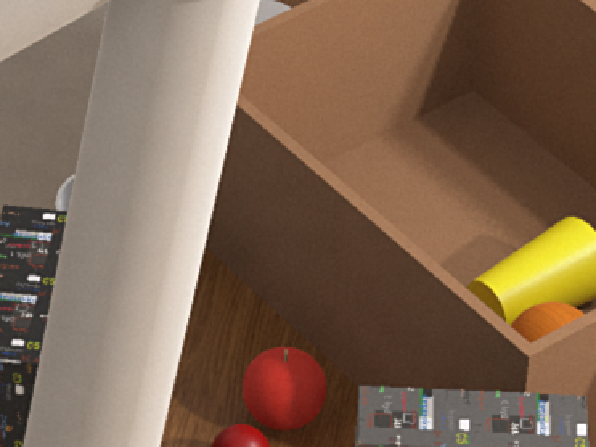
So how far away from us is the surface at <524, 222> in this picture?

2.78 m

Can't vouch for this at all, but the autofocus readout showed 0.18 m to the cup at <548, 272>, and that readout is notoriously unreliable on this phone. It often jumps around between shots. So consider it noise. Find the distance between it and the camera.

2.66 m

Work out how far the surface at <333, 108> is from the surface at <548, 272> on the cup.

0.25 m

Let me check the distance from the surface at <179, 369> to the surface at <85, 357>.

0.63 m

